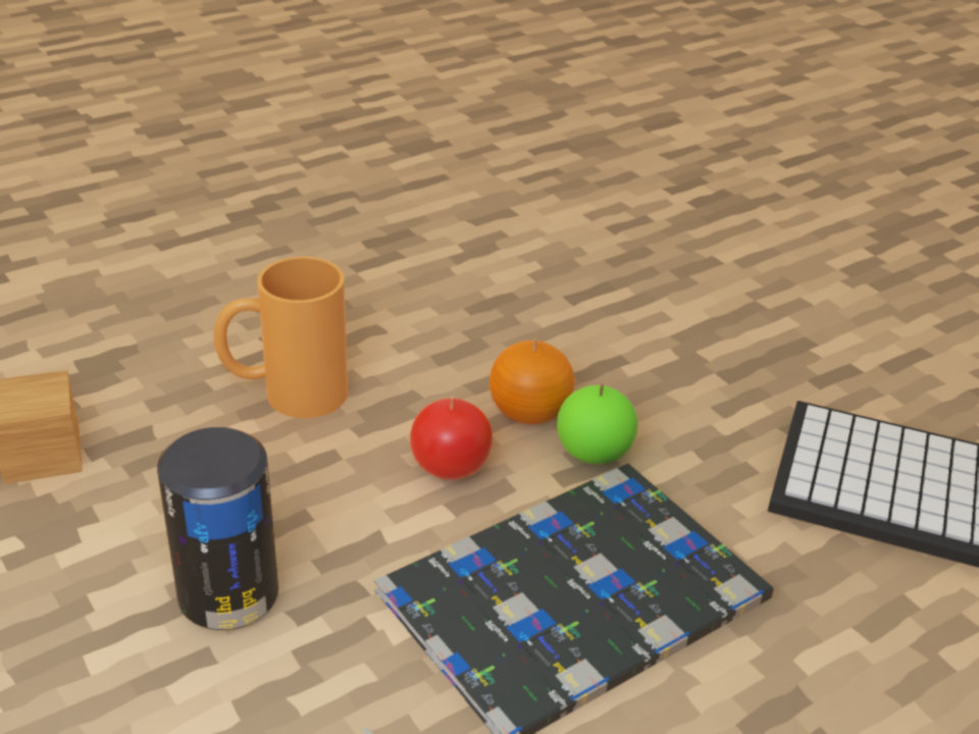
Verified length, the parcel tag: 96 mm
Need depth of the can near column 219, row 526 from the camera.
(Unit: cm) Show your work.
Actual size ≈ 13.3 cm
Edges: (208, 427), (227, 629)
Size in the image = sqrt((227 - 208)^2 + (629 - 427)^2) = 203 px
Focal length ≈ 1240 px
Depth = focal length * actual size / size in the image = 1240 * 13.3 / 203 = 81.2 cm
